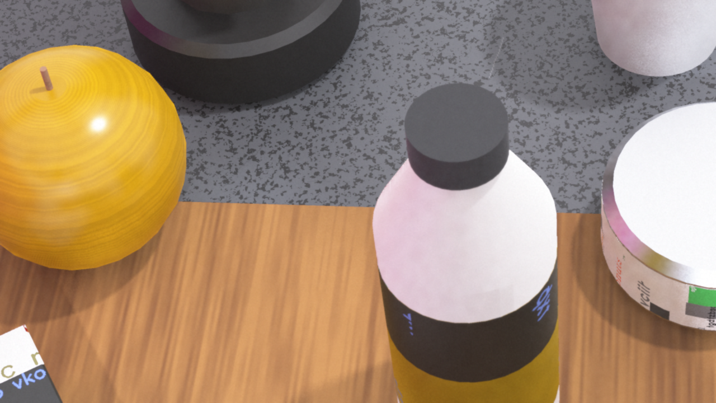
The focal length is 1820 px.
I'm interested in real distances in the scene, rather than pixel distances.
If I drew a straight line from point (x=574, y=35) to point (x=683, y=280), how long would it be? 15.4 centimeters
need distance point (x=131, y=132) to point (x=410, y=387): 13.9 centimeters
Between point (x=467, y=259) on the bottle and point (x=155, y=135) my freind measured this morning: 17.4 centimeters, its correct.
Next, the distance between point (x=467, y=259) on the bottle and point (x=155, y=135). 17.4 centimeters
